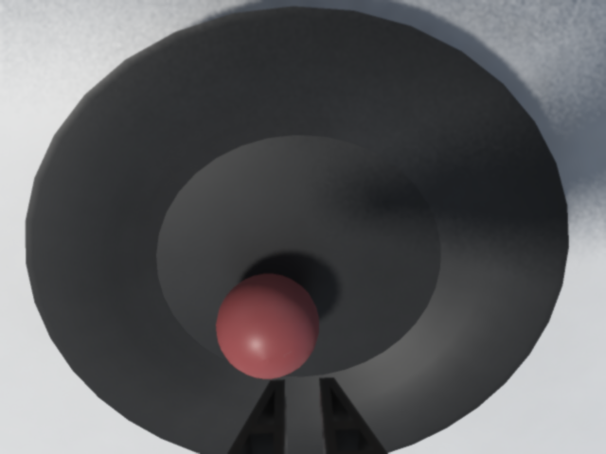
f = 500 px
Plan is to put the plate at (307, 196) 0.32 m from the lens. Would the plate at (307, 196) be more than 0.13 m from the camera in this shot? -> yes
